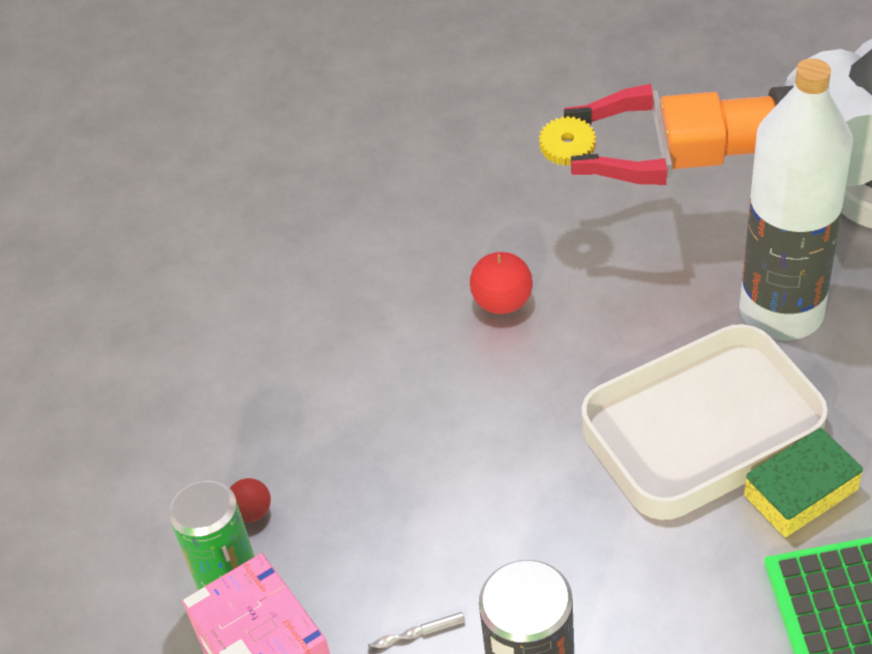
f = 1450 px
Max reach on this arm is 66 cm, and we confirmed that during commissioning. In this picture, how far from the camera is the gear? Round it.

The distance between the lens and the gear is 144 cm.

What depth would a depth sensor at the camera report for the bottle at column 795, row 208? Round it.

The camera sees the bottle at column 795, row 208 at a depth of 134 cm.

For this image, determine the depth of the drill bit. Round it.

The distance from the camera to the drill bit is 124 cm.

